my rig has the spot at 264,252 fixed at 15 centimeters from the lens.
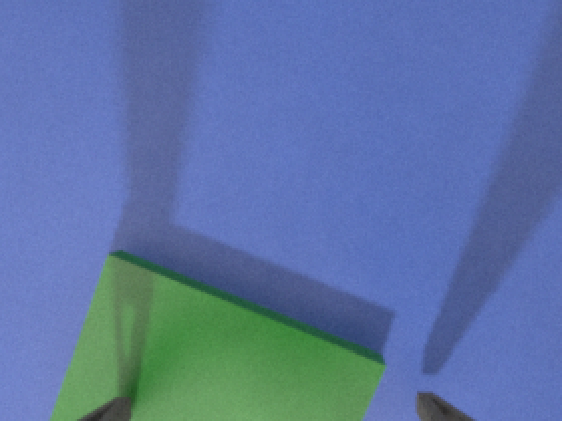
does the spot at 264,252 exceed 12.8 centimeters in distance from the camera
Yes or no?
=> yes
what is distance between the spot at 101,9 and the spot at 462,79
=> Straight line: 11.2 centimeters.
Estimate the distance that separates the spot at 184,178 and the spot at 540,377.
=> I get 13.2 centimeters.
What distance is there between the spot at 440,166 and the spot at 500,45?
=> It comes to 3.9 centimeters.
